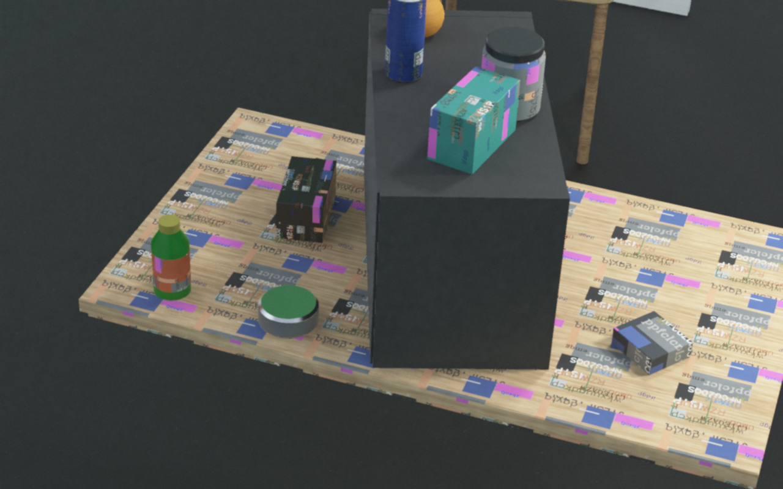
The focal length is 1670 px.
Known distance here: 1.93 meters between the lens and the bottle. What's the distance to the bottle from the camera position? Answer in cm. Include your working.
Distance ≈ 193.0 cm (as stated)
No estimate is needed, so the answer is 193.0 cm.
